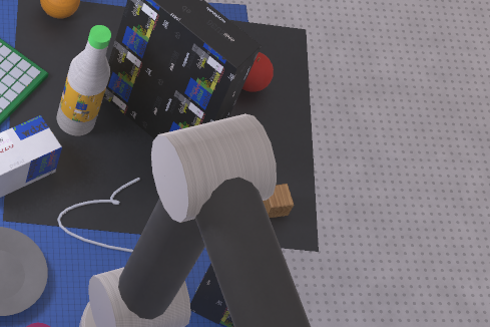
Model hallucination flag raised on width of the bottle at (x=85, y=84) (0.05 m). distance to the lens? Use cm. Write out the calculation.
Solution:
True size ≈ 5.8 cm
Edge pixels: (67, 74), (106, 85)
Apparent size = √((106 - 67)² + (85 - 74)²) = 41 px
Focal length ≈ 1470 px
Depth = focal length × true size / apparent size = 1470 × 5.8 / 41 = 208.0 cm
